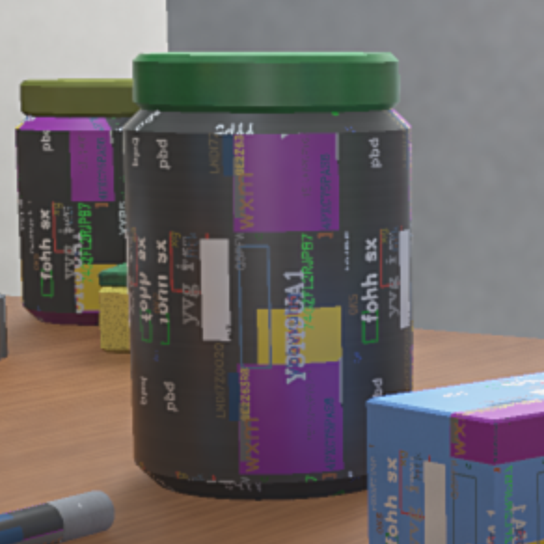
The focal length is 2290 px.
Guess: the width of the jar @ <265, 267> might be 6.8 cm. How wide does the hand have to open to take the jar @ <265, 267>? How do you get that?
Depth ~ 62.0 cm
Endpoints: (127, 277), (410, 274)
Span in the image = sqrt((410 - 127)**2 + (277 - 274)**2) = 283 px
Physical span = depth * span in the image / focal length = 62.0 * 283 / 2290 = 7.7 cm
